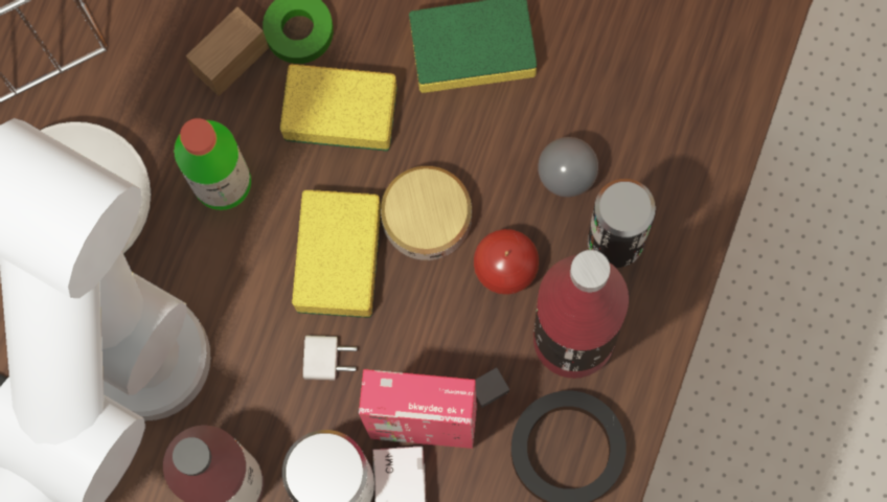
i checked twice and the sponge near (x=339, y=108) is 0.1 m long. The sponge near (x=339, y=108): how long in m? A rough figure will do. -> You said it's 0.1 m.
